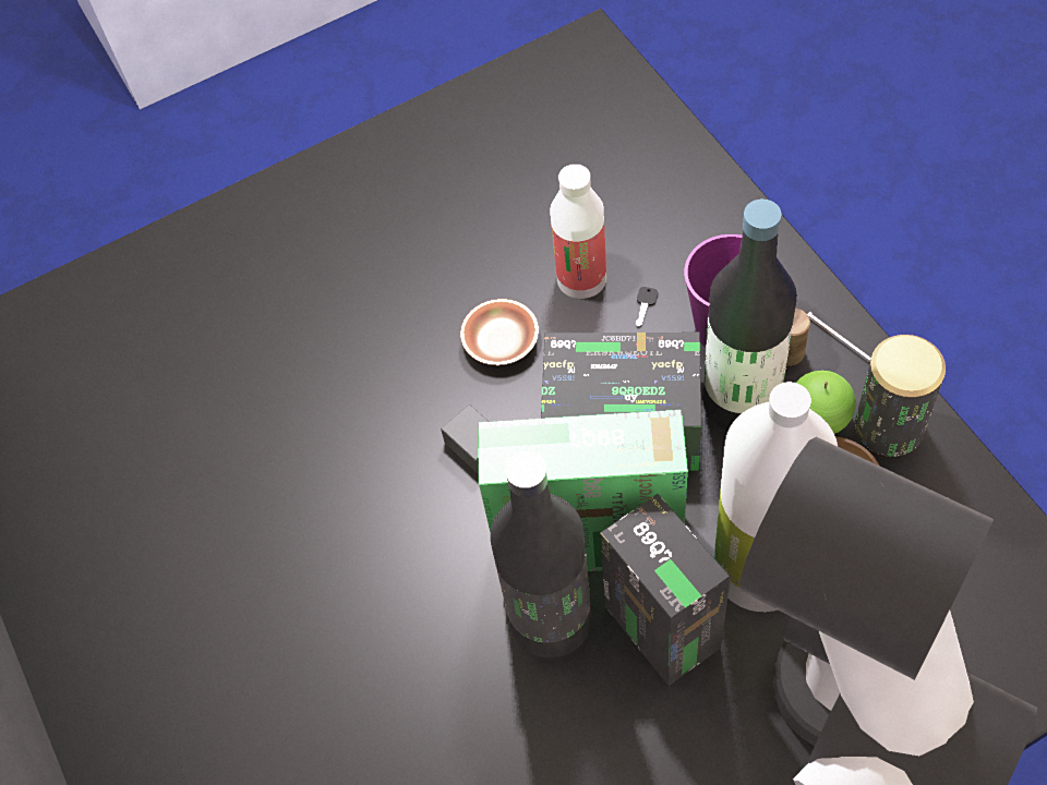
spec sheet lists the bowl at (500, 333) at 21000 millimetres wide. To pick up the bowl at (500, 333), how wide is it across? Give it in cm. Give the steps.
21000 millimetres can't be right, so I'll go by the picture.
Distance ≈ 142.7 cm
Endpoints: (461, 332), (537, 332)
Size in the image = 537 - 461 = 76 px
Focal length ≈ 1380 px
Actual size = distance · size in the image / focal length = 142.7 · 76 / 1380 = 7.9 cm
